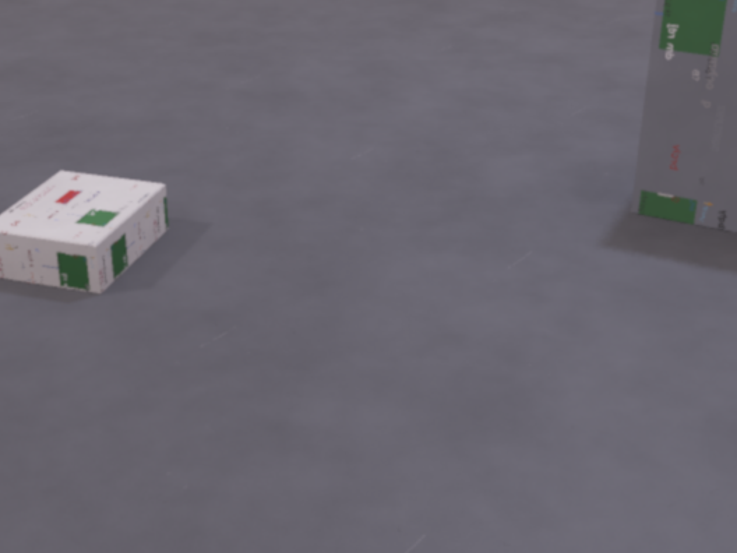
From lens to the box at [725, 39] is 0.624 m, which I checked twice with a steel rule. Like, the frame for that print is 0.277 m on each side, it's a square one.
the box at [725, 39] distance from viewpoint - 0.624 m
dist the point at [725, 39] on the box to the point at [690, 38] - 0.018 m
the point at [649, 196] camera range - 0.677 m
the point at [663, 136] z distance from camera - 0.66 m
